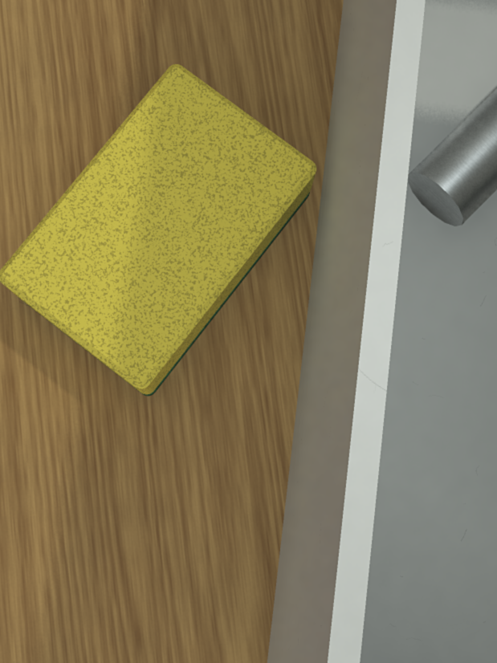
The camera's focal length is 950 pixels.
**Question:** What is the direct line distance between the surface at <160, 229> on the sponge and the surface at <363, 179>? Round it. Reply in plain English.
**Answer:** Roughly 12cm.

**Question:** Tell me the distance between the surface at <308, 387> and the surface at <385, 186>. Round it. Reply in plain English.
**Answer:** Approximately 13cm.

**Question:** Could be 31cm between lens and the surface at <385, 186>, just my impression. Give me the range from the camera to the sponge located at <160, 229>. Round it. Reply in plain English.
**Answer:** The camera is 33cm from the sponge located at <160, 229>.

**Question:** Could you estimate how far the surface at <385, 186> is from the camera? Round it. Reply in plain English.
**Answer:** It's about 19cm away.

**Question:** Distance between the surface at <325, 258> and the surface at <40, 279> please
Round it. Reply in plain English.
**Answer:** About 10cm apart.

